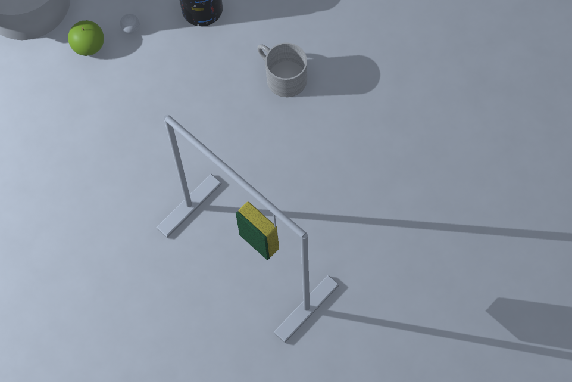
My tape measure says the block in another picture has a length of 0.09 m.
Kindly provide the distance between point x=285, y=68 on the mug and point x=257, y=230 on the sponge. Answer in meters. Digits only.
0.6
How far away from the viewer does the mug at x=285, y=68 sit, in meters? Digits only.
2.86
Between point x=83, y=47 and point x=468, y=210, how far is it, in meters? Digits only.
0.88
